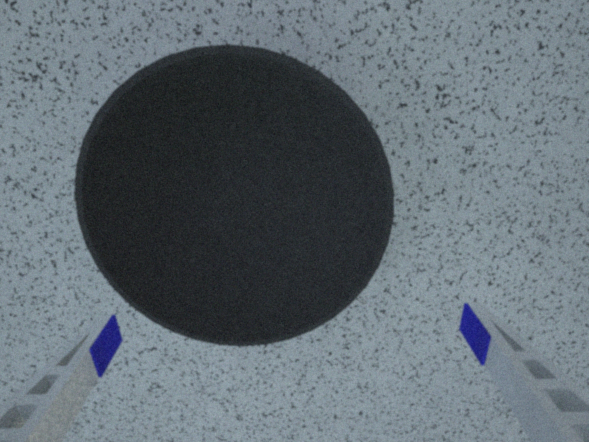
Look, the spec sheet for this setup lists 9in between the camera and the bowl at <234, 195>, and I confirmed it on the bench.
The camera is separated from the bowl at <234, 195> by 9in.
